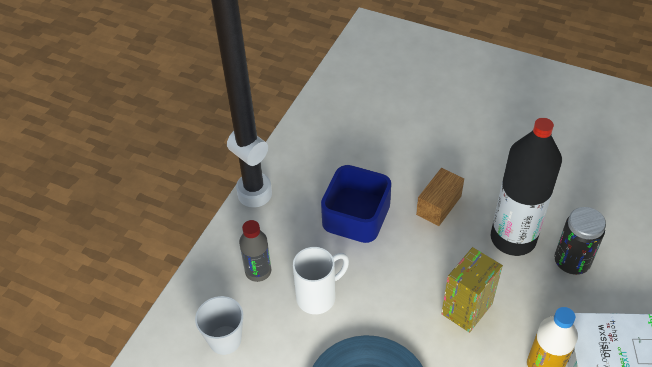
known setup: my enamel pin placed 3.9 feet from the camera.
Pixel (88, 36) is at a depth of 9.8 feet.
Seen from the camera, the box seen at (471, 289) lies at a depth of 4.2 feet.
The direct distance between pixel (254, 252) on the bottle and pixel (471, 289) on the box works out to 1.2 feet.
